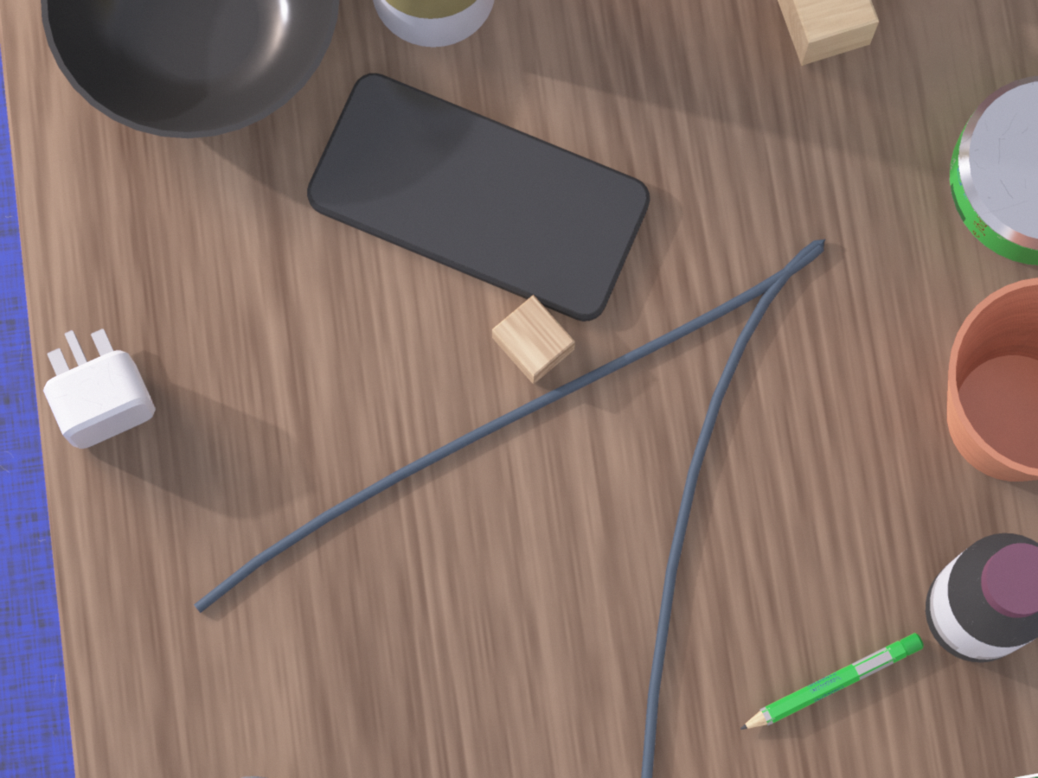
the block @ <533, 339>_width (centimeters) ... 2.7
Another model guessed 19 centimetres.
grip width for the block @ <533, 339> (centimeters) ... 2.7
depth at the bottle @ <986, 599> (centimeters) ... 112
